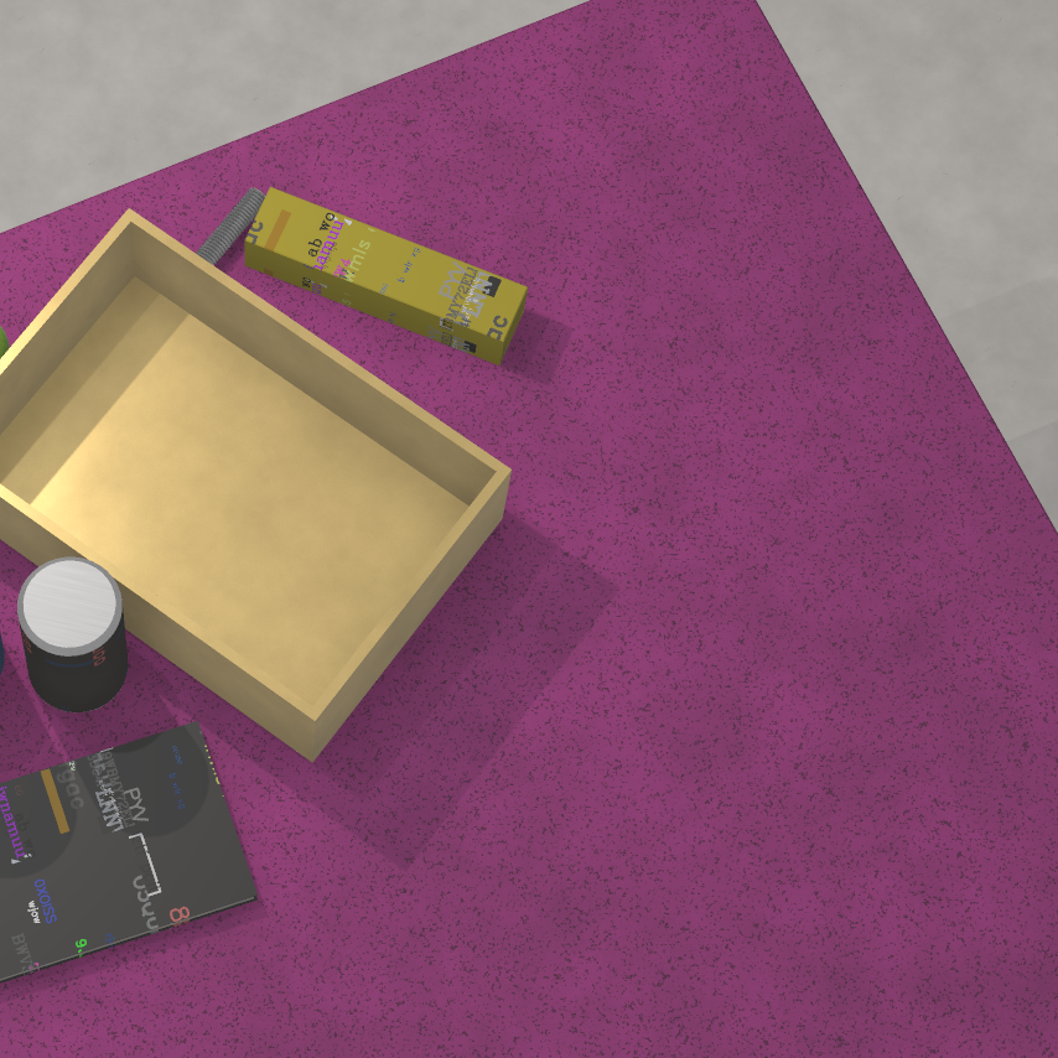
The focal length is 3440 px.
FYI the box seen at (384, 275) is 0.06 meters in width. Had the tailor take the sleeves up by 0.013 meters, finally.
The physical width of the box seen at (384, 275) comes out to 0.06 meters.
